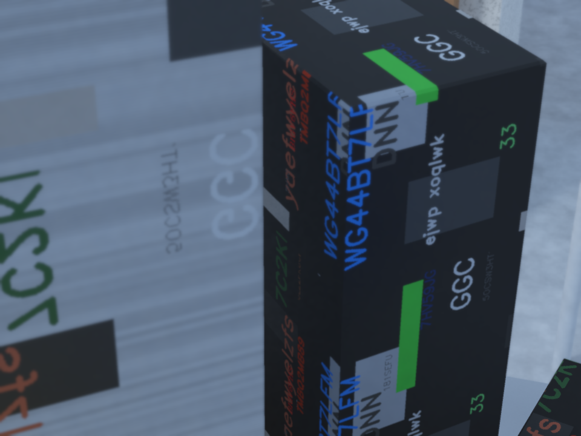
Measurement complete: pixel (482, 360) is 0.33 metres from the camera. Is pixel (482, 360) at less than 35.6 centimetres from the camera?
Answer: Yes.
